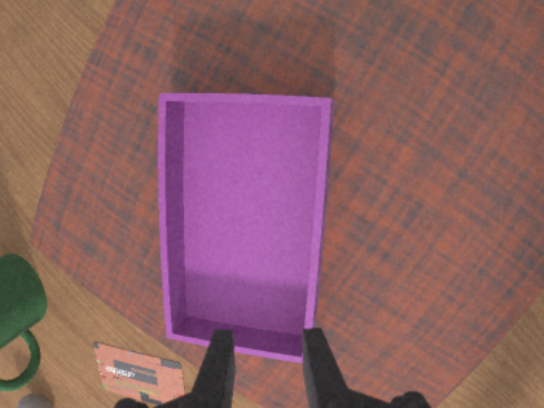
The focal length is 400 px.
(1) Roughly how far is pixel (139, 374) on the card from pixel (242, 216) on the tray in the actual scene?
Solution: 175 mm.
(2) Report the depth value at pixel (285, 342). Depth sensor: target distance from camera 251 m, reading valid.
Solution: Roughly 251 mm. The 251 m figure must have the wrong number or unit.
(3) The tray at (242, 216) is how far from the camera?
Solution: 250 mm.
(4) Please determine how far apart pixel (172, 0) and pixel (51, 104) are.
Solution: 122 mm.
